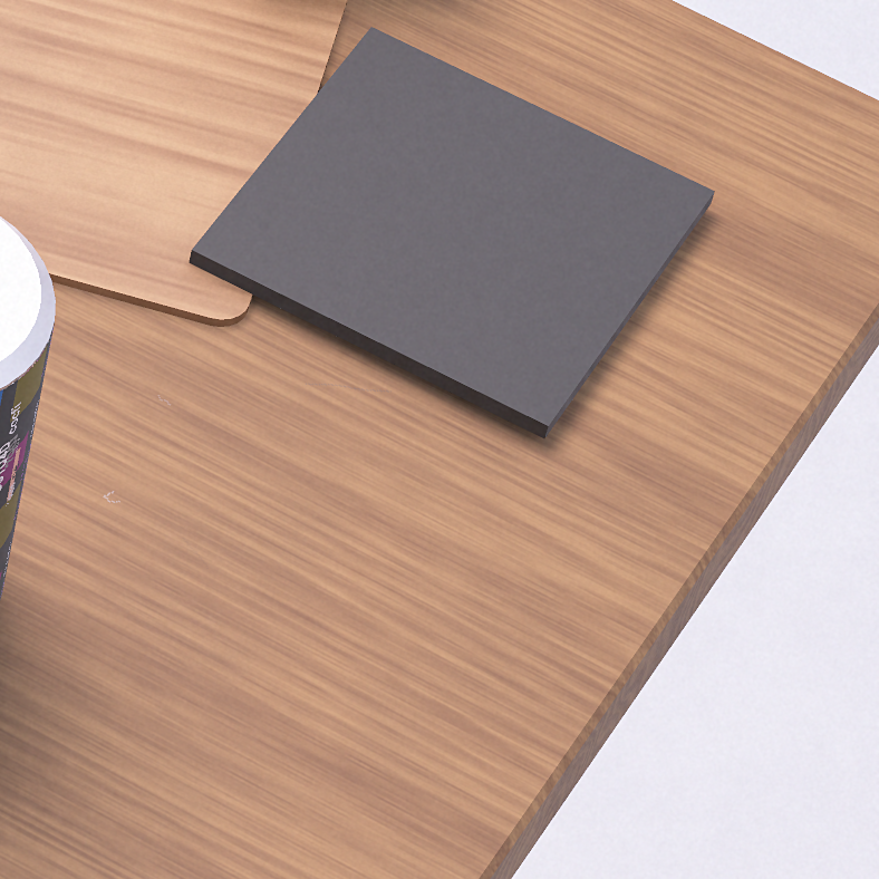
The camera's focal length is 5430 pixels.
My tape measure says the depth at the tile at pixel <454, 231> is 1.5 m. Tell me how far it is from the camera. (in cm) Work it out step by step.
Distance ≈ 150.0 cm (your figure)
So the depth is 150.0 cm.
